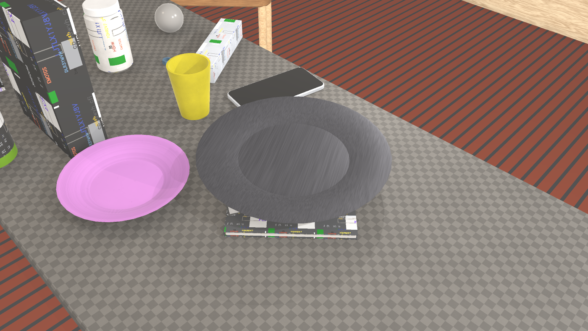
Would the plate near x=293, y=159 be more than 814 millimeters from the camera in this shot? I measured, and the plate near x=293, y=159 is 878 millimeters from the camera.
Yep
